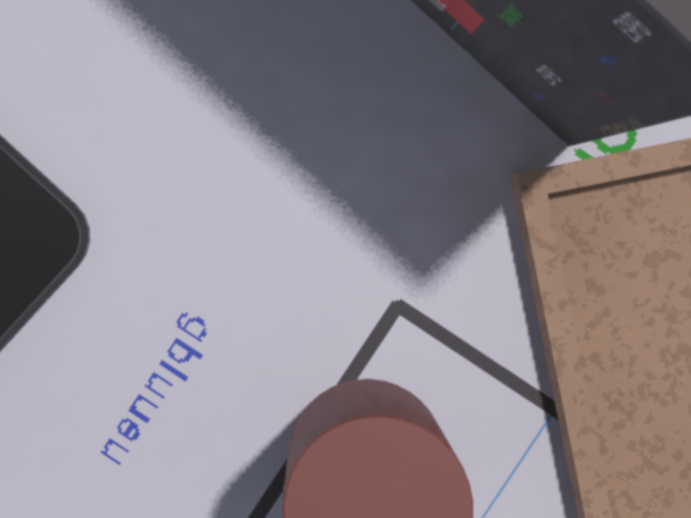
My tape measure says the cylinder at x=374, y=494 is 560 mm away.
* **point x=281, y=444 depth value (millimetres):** 682
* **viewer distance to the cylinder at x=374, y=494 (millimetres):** 560
